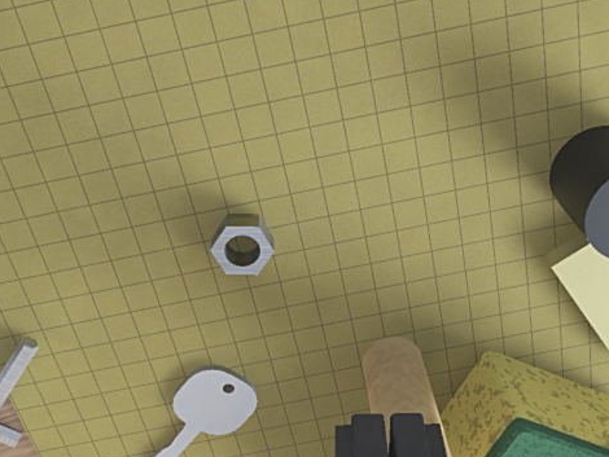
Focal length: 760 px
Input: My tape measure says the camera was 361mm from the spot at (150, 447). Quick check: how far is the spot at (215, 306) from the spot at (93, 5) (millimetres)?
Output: 131mm
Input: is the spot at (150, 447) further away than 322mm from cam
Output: yes
